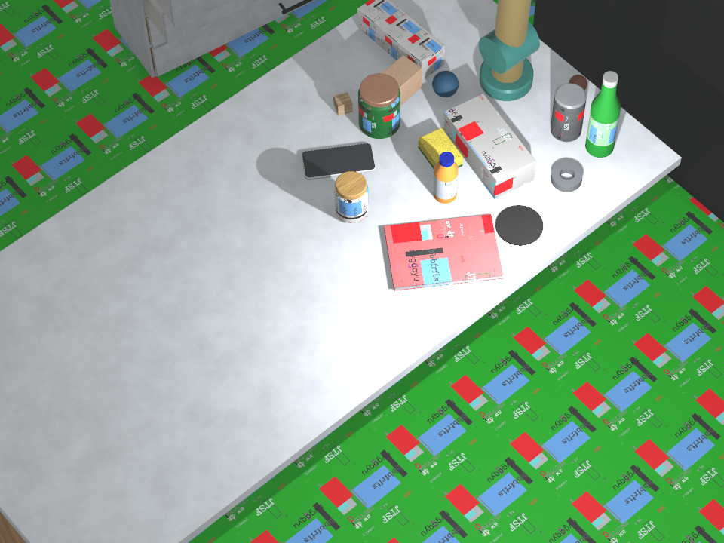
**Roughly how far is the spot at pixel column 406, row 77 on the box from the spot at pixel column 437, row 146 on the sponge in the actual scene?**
Around 0.6 feet.

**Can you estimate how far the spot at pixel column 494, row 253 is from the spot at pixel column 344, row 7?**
Around 4.7 feet.

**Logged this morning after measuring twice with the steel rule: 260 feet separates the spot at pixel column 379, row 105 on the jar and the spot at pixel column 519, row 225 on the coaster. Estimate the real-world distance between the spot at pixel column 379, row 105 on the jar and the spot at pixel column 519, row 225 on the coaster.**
Roughly 1.2 feet. The 260 feet figure must have the wrong number or unit.

